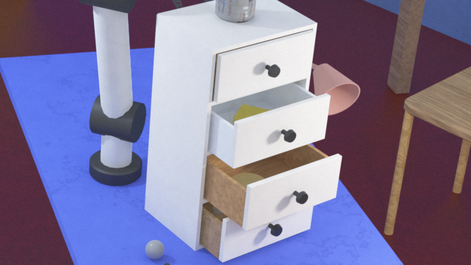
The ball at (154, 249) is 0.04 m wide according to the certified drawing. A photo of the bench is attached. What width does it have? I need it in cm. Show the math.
Real size = 4.0 cm (from the question)
No estimate is needed, so the answer is 4.0 cm.
